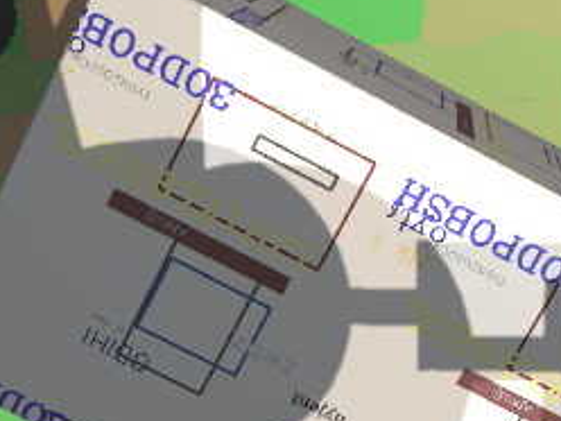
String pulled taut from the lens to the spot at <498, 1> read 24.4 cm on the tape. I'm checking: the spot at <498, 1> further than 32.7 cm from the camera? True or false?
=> False.
